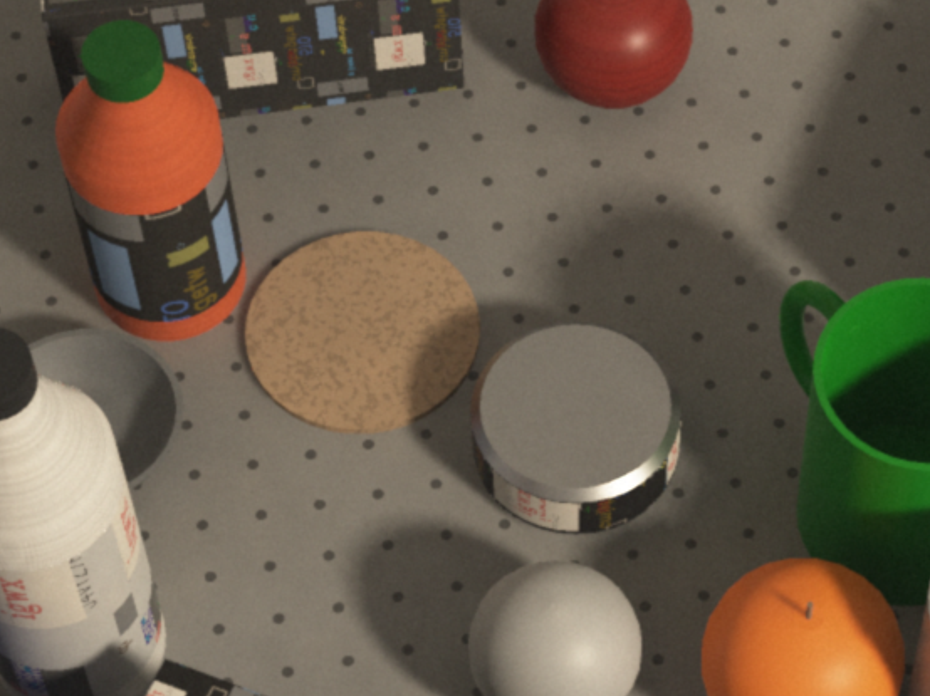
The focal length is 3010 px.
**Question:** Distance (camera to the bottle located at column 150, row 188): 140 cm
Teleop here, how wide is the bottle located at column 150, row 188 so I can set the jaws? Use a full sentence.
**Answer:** Edge to edge, the bottle located at column 150, row 188 spans 7.4 cm.

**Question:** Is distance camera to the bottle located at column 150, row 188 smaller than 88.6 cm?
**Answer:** No.

